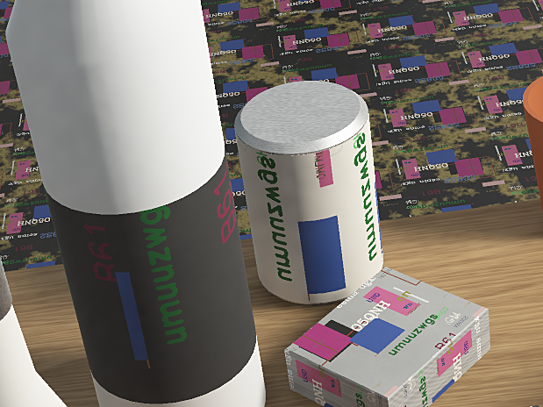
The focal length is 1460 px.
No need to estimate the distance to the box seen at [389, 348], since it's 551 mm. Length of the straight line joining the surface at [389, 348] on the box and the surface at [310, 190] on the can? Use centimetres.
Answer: Approx. 7.1 cm.
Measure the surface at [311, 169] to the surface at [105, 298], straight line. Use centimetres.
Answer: Approx. 10.9 cm.
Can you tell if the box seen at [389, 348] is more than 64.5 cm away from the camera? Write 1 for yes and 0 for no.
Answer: 0
